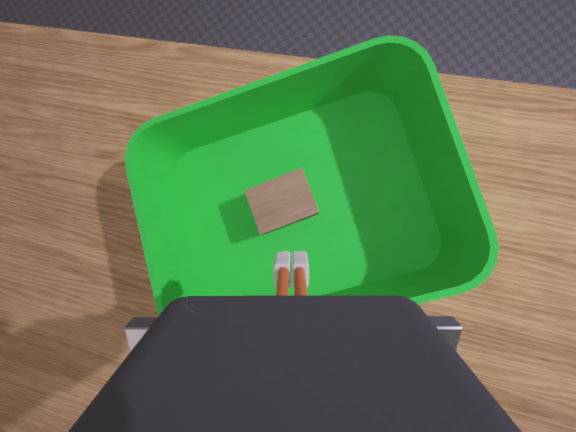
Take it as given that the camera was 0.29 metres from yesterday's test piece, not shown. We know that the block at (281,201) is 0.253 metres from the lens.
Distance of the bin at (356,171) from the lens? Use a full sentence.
The camera sees the bin at (356,171) at a depth of 0.281 metres.
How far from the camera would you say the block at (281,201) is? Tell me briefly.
The depth at the block at (281,201) is 0.253 metres.
